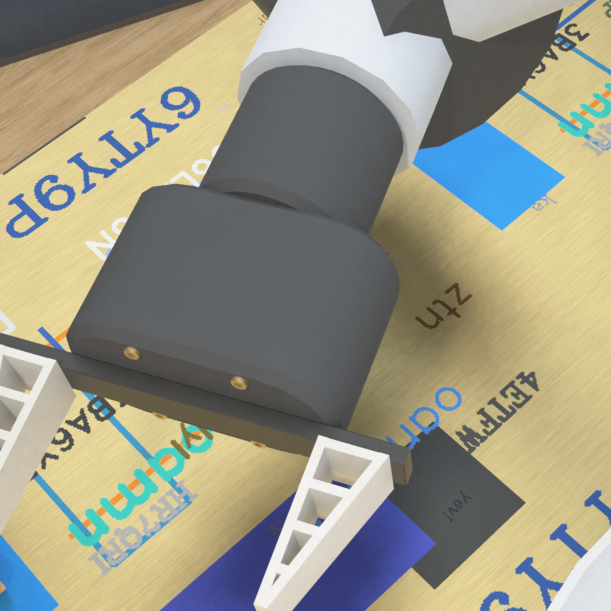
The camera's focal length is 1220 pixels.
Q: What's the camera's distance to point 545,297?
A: 19.7 in.
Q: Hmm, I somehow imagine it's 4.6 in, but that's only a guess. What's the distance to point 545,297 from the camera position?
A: 19.7 in.
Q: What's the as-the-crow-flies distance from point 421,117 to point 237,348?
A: 4.5 in.
